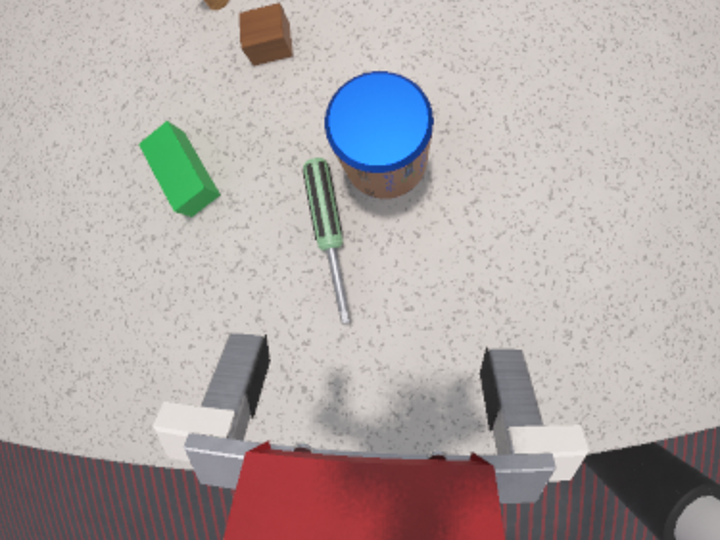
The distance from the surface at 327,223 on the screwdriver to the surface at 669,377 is 35.8 centimetres.
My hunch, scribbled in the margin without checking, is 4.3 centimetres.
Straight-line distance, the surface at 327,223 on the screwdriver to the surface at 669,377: 35.8 centimetres.
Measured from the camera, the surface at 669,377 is 37.6 centimetres away.
